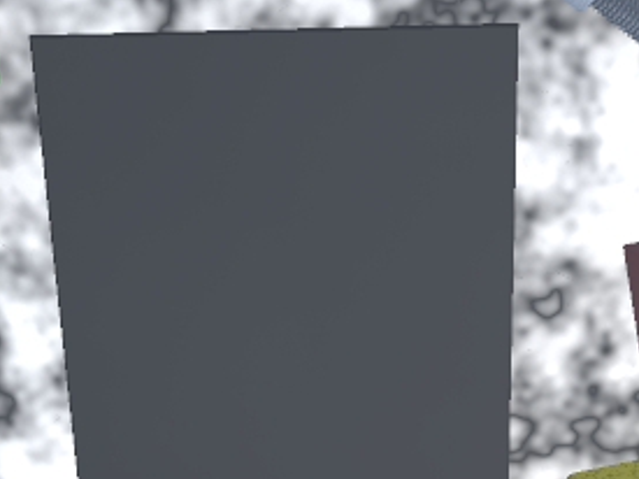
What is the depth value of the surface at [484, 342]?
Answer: 189 mm
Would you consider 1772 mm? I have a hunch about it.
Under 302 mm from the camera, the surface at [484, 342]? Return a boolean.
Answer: true
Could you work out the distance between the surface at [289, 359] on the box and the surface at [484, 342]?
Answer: 48 mm
